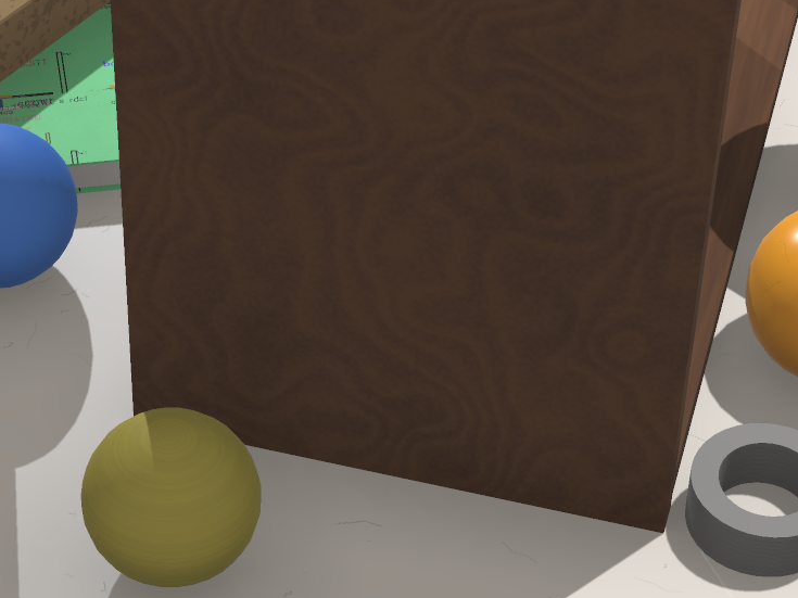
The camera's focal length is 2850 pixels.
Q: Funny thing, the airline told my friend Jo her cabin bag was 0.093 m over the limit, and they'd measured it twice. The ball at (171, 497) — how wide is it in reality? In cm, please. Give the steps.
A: Depth: about 87.5 cm
Edges: (81, 497), (260, 497)
Apparent size = 260 - 81 = 179 px
Actual size = depth * apparent size / focal length = 87.5 * 179 / 2850 = 5.5 cm
